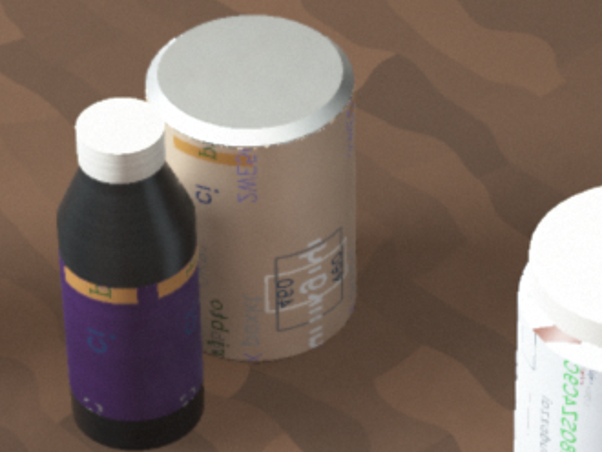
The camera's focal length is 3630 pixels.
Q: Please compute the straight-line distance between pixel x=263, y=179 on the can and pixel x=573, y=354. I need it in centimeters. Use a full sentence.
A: Taking depth into account, pixel x=263, y=179 on the can and pixel x=573, y=354 are 14.5cm apart.
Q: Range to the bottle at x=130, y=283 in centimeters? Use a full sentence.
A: The bottle at x=130, y=283 is at a depth of 124.4cm.
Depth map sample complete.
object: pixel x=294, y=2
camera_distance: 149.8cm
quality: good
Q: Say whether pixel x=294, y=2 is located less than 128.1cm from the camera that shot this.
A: No
